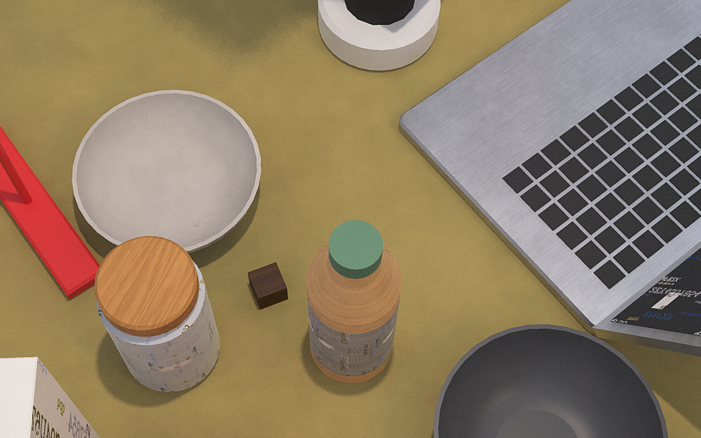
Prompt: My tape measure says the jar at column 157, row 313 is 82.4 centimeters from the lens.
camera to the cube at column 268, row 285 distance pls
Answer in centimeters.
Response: roughly 98.1 centimeters

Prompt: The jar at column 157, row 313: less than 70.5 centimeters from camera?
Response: no

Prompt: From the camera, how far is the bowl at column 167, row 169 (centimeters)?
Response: roughly 106.1 centimeters

